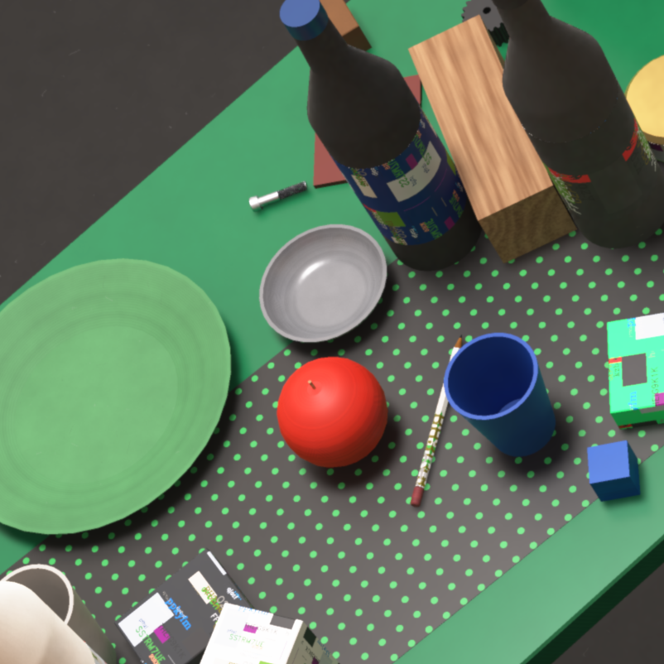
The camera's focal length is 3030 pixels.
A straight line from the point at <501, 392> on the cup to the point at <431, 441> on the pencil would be 0.06 m long.
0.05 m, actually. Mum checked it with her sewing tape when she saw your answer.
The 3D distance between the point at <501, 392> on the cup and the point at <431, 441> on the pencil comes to 0.05 m.
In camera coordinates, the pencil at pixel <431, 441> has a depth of 1.75 m.
